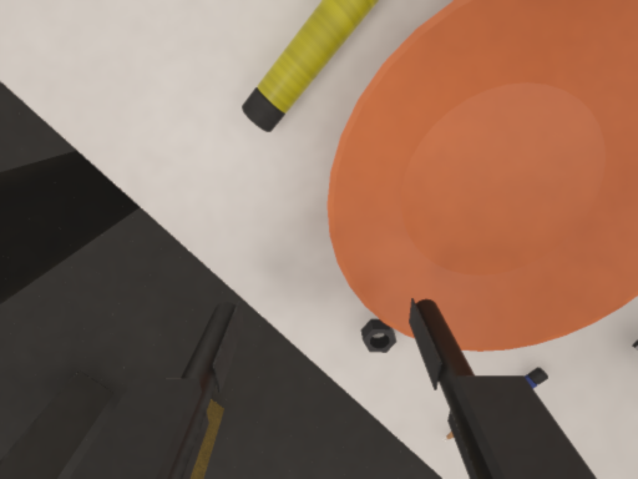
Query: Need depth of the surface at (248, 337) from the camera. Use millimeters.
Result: Roughly 1331 millimetres.
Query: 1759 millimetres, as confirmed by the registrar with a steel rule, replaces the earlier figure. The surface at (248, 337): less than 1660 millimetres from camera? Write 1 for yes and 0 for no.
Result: 0
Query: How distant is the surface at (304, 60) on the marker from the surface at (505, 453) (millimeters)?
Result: Roughly 195 millimetres.
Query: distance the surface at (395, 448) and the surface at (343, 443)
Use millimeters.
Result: Roughly 352 millimetres.
